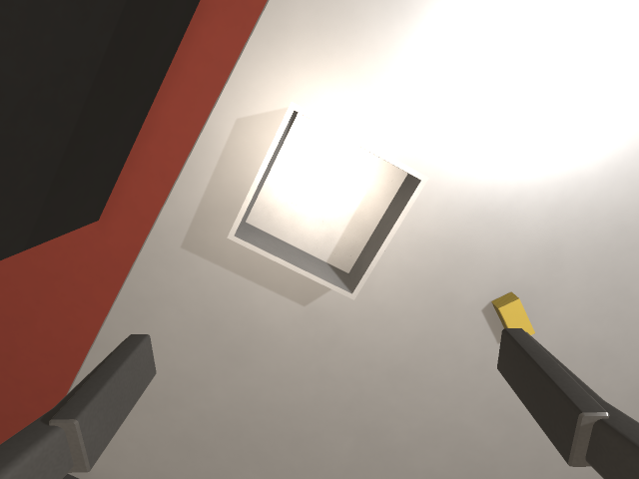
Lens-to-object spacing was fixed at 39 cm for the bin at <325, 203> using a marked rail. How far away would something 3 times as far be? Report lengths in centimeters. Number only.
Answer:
117
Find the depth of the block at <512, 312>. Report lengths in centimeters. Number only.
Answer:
40.7
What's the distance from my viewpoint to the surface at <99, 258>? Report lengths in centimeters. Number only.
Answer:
115.9
